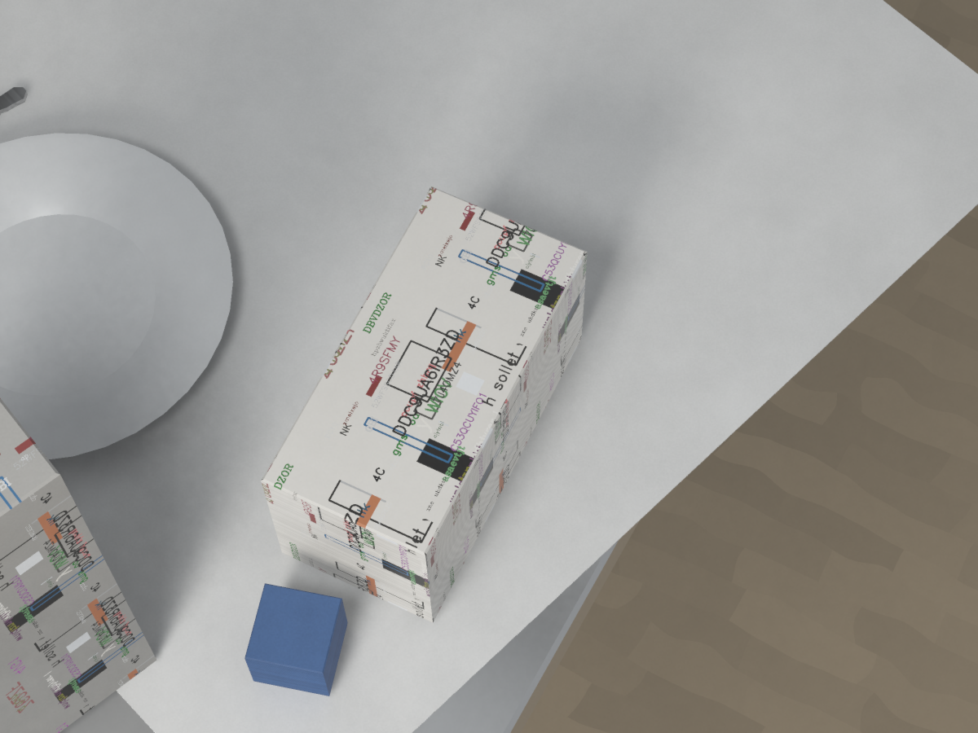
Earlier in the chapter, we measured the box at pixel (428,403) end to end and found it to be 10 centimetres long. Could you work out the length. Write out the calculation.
Real size ~ 10.0 cm (from the question)
Answer: 10.0 cm
